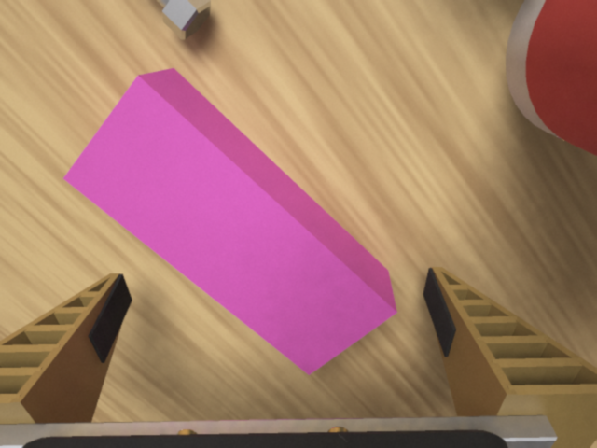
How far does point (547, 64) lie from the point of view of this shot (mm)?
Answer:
99 mm.
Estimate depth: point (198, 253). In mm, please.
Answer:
131 mm.
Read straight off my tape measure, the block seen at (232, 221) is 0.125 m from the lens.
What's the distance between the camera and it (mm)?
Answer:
125 mm.
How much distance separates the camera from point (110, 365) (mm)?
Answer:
192 mm.
